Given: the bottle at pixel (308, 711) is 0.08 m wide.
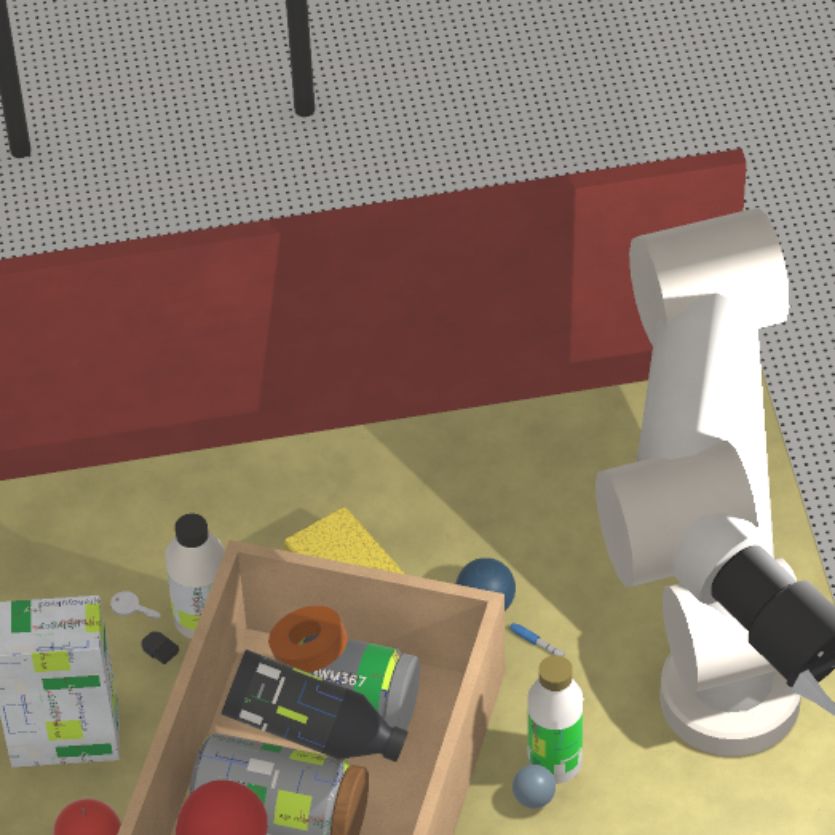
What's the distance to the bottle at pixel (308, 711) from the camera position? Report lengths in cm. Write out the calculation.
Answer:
Physical size ≈ 8.0 cm (as stated)
Edges: (305, 747), (329, 683)
Size in pixels = sqrt((329 - 305)^2 + (747 - 683)^2) = 68 px
Focal length ≈ 3470 px
Distance from the camera = focal length * physical size / size in pixels = 3470 * 8.0 / 68 = 408.2 cm
